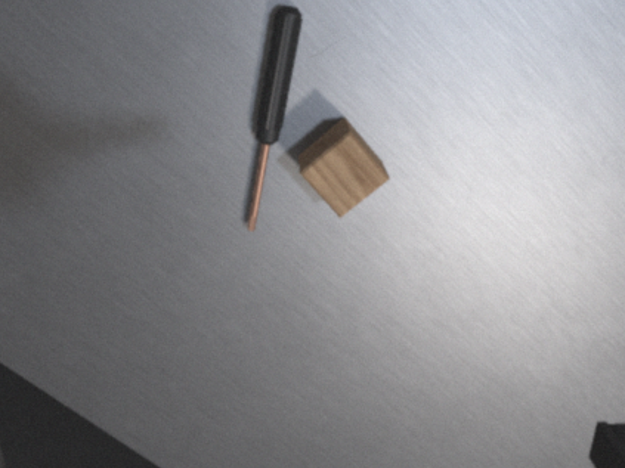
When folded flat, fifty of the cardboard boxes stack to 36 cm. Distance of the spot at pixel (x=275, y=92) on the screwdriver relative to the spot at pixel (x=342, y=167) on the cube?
5.6 cm

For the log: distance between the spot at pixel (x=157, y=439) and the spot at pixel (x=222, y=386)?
7.1 cm

